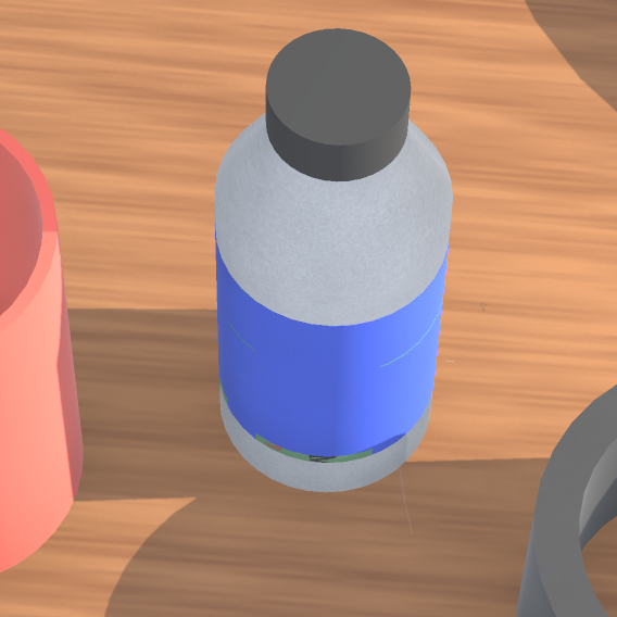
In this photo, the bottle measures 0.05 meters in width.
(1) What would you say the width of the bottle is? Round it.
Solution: 0.05 meters.
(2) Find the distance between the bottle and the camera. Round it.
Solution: 0.58 meters.
